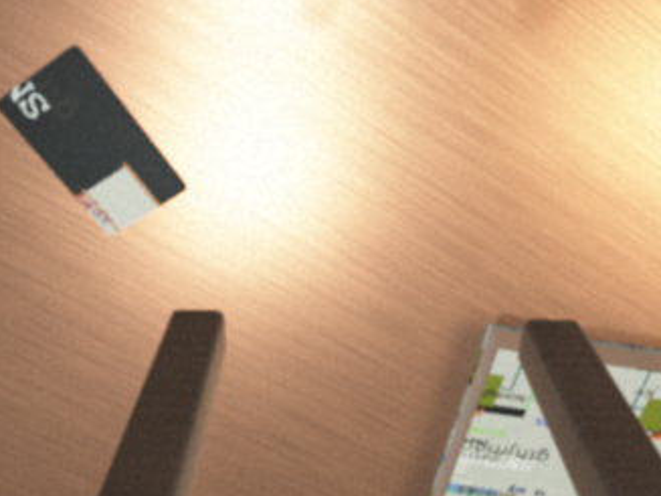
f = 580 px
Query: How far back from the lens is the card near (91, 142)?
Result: 11 inches
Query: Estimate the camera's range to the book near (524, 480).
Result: 14.3 inches
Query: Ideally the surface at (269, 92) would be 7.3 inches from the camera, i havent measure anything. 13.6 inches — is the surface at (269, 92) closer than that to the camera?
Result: Yes
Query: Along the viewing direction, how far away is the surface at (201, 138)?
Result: 11 inches
